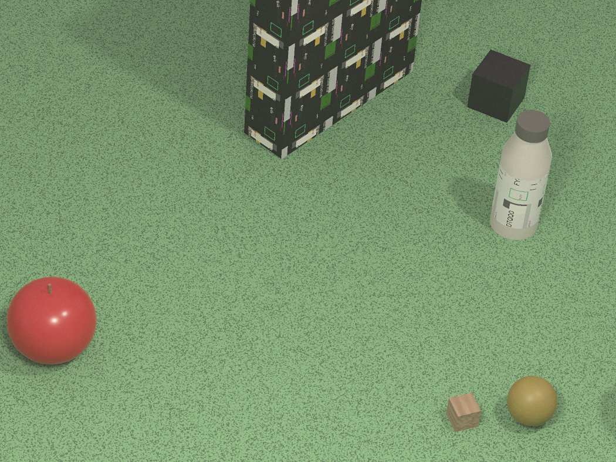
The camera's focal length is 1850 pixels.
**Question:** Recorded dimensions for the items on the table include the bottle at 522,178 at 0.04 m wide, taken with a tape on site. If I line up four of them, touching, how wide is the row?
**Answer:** 0.16 m

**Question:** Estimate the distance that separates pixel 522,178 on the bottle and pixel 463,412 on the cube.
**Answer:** roughly 0.22 m

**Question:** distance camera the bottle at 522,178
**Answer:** roughly 1.5 m

